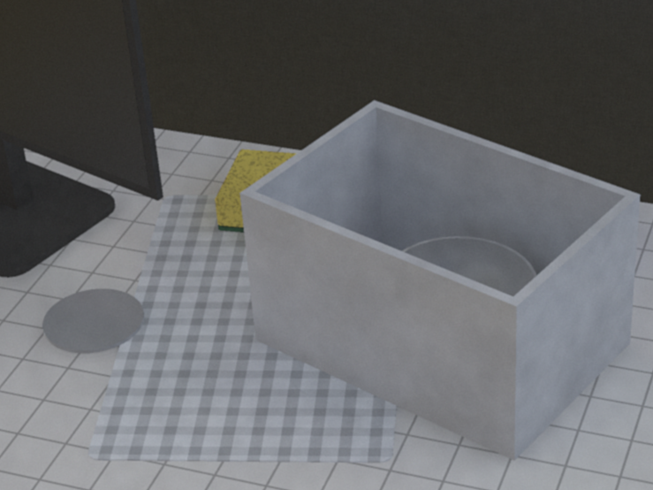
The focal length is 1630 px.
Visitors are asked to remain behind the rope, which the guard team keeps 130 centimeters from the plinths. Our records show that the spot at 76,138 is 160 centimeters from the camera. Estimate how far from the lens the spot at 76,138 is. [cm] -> 160 centimeters
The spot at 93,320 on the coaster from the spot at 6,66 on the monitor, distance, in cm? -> approx. 26 centimeters
